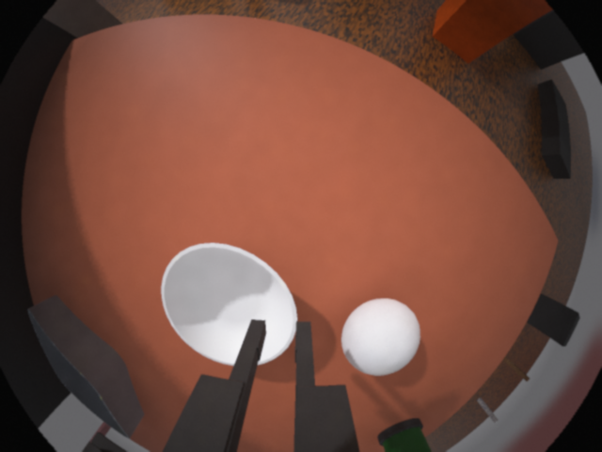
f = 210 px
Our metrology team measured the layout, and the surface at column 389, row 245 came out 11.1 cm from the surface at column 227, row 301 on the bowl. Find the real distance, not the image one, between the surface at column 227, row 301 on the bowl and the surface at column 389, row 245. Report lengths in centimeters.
I get 11.1 cm.
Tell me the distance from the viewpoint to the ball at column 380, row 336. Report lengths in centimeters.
8.7 cm from the camera.
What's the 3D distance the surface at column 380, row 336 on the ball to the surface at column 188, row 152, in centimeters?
15.2 cm
